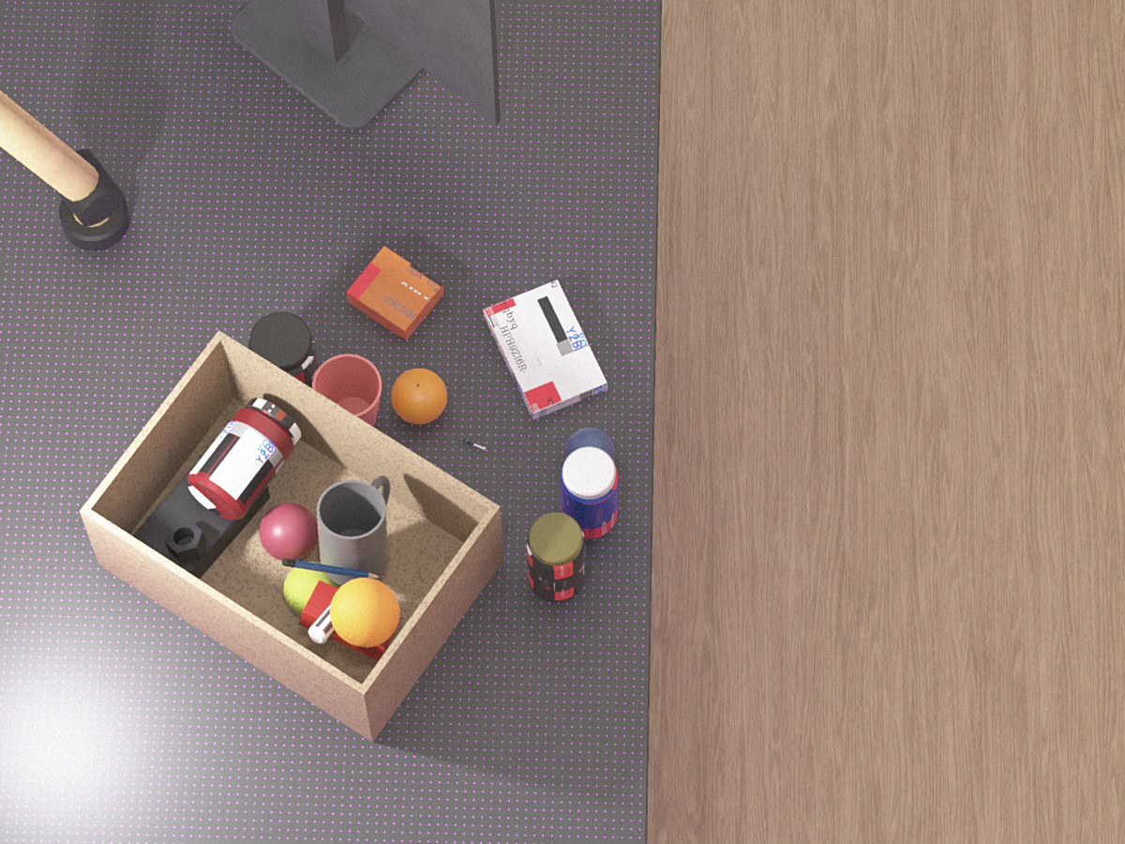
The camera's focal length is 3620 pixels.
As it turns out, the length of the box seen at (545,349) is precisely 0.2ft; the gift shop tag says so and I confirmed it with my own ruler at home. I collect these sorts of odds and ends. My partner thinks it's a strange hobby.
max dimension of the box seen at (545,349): 0.2ft
